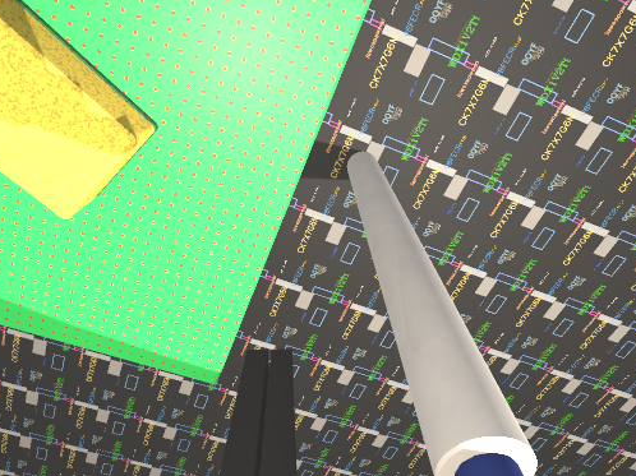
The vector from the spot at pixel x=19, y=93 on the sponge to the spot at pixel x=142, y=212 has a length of 3.8 inches.
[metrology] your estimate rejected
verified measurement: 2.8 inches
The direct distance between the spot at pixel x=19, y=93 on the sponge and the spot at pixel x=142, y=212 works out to 2.8 inches.
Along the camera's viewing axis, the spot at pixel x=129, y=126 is 6.1 inches out.
